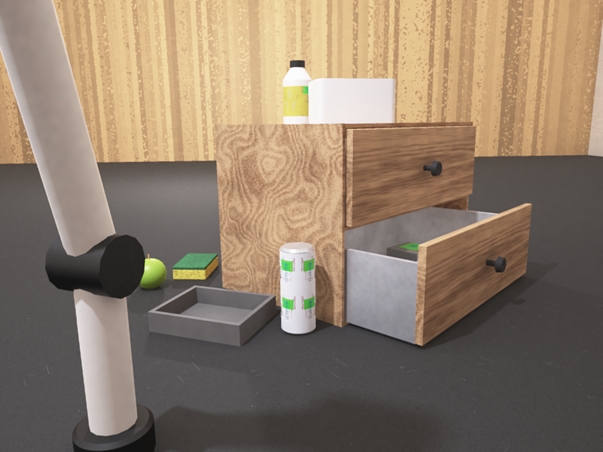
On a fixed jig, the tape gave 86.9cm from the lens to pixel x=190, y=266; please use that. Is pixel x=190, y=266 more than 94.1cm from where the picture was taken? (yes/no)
no
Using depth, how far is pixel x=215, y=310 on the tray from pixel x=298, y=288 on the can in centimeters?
about 16.7cm
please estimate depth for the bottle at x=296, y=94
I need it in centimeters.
about 81.6cm
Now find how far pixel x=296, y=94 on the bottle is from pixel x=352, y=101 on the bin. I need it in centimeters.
about 13.4cm
